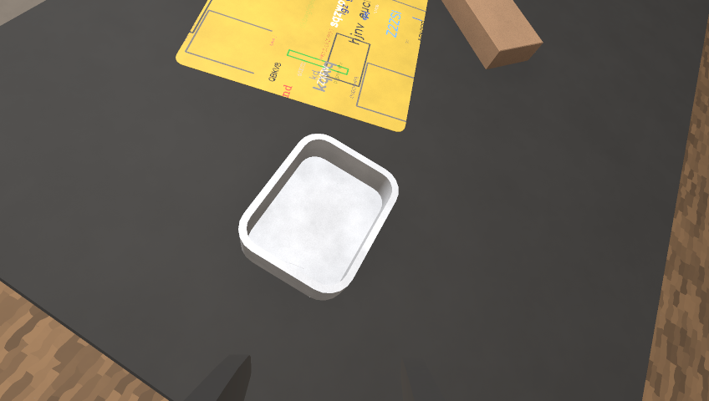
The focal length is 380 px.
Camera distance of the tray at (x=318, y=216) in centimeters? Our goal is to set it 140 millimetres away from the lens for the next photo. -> about 35.6 cm
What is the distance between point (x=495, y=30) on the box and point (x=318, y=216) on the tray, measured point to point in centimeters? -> about 33.5 cm
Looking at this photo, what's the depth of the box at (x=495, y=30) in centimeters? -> about 47.7 cm
